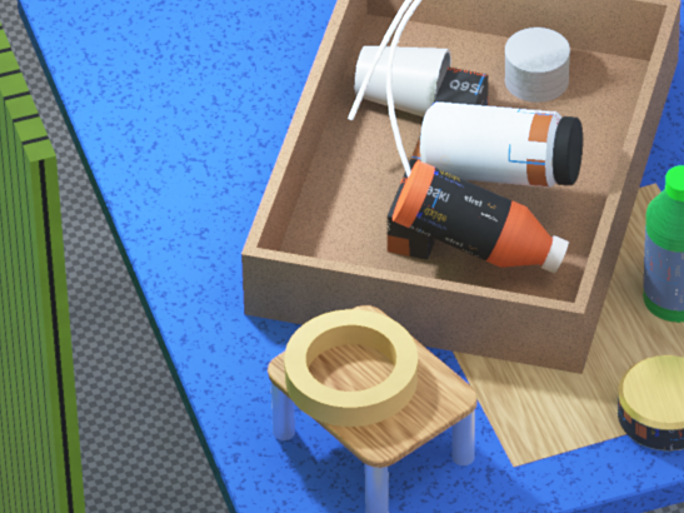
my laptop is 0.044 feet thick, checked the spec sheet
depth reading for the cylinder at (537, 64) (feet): 14.8
